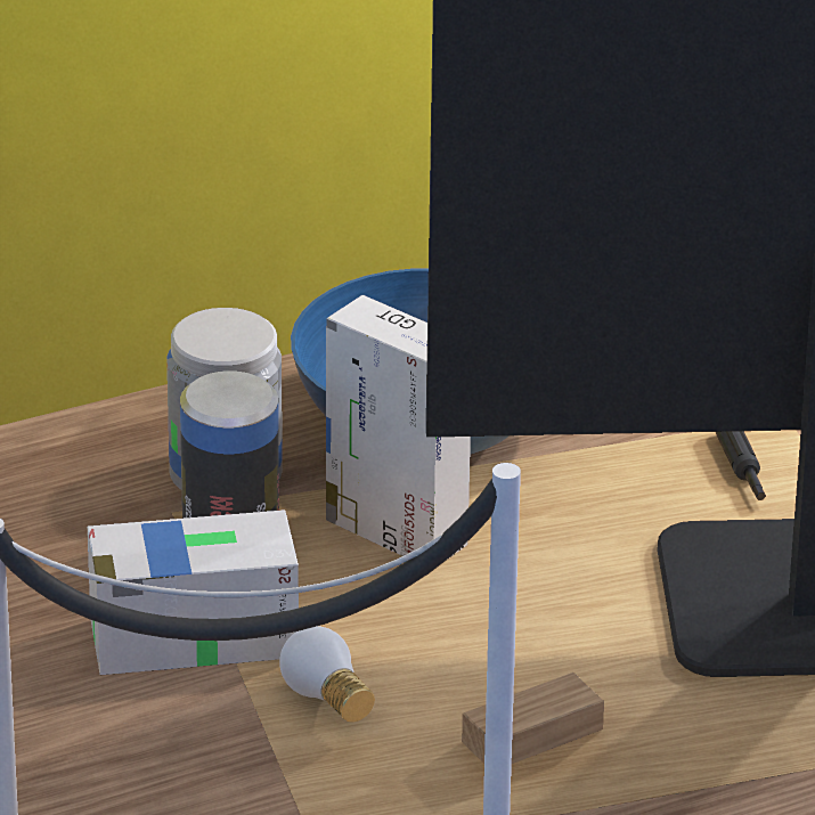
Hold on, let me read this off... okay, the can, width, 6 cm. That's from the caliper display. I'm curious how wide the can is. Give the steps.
Actual span ≈ 6.0 cm (your figure)
There's nothing to calculate: the width is 6.0 cm.
